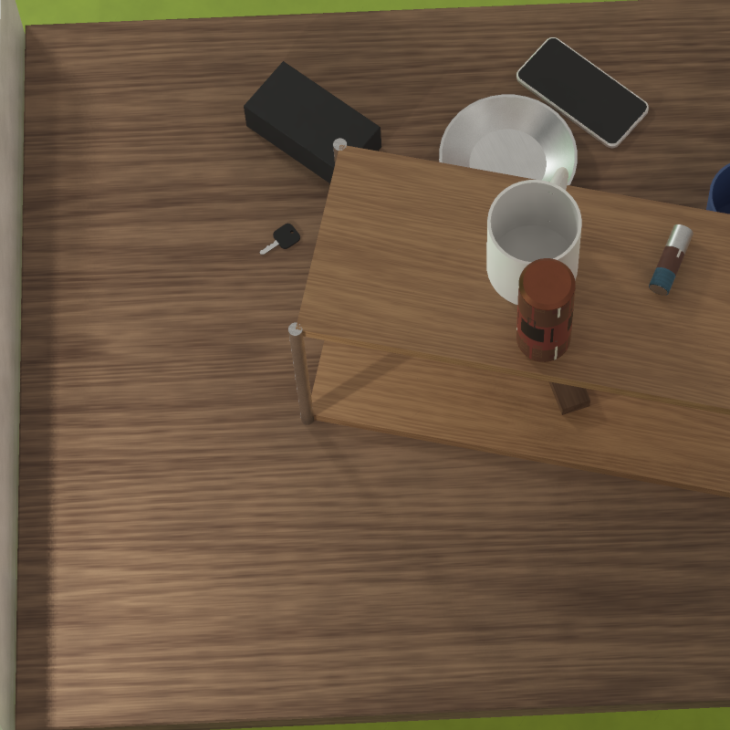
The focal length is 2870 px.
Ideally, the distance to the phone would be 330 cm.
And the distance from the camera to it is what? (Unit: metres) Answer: 3.16 m
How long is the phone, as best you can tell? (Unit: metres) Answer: 0.14 m
